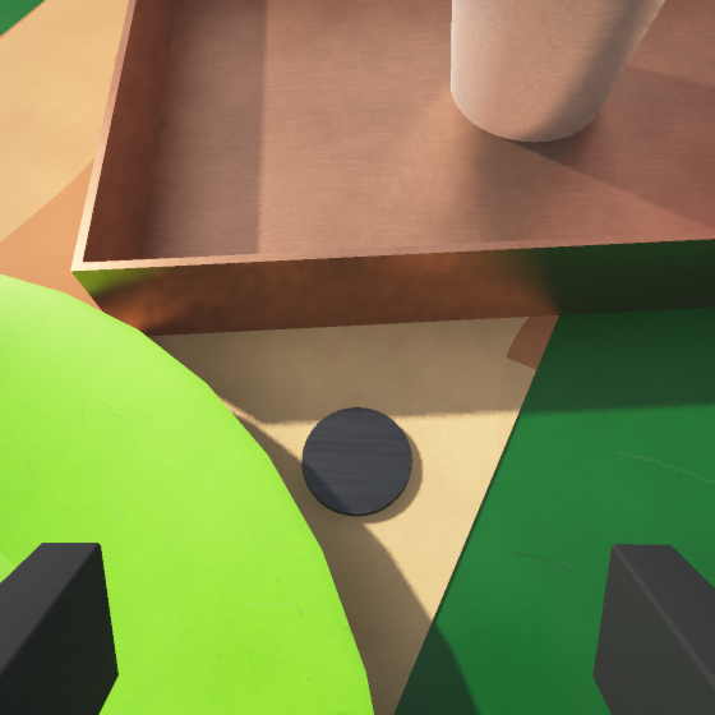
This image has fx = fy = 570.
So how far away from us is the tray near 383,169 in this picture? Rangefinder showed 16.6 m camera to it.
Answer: That 16.6 m doesn't fit this picture. I'd estimate 16.6 centimetres.
